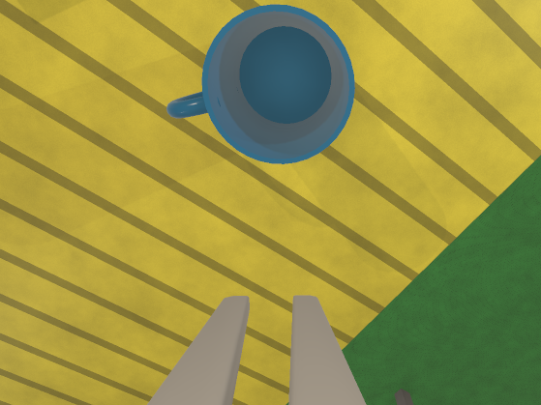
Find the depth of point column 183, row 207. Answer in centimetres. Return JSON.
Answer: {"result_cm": 34}
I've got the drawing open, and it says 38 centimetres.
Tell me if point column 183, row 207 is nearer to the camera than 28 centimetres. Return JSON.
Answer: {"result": false}
